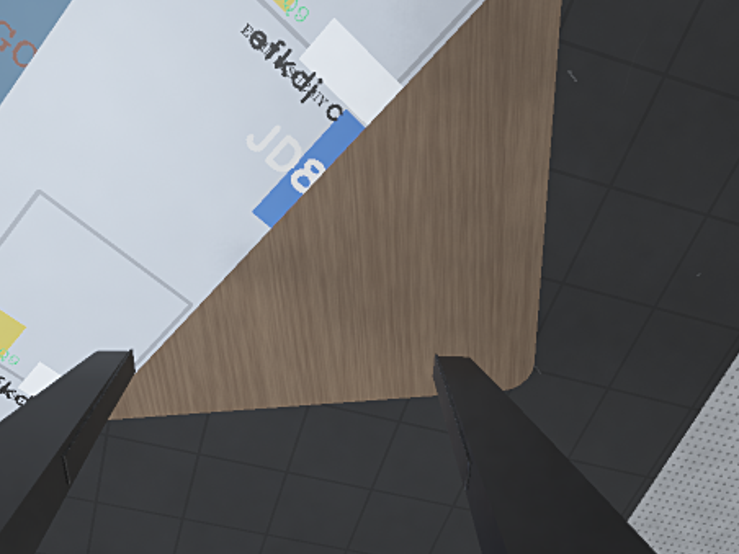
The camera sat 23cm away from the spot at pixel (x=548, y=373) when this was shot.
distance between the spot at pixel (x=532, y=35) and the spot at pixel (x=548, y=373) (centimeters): 12.2
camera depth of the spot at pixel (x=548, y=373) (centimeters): 23
